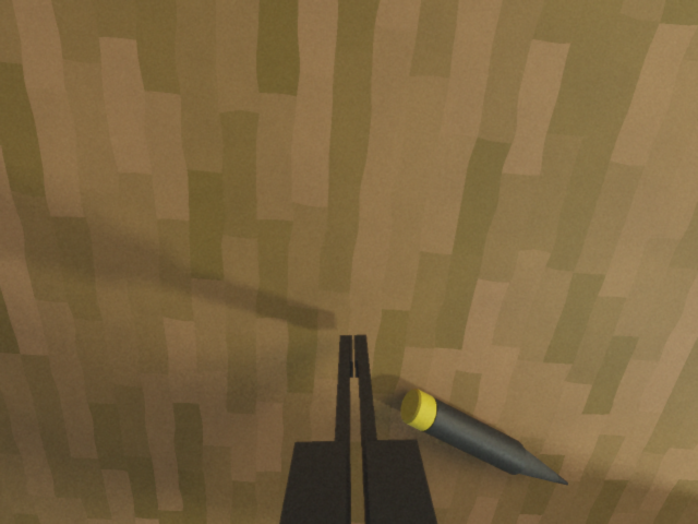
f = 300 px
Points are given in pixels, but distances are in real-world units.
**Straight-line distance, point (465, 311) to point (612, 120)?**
10.3 cm

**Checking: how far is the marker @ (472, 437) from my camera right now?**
15.5 cm

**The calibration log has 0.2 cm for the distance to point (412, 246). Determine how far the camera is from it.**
I think there's been a mix-up: it looks like 14.2 cm, not 0.2 cm.

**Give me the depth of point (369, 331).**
15.5 cm

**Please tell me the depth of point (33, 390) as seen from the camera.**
16.4 cm

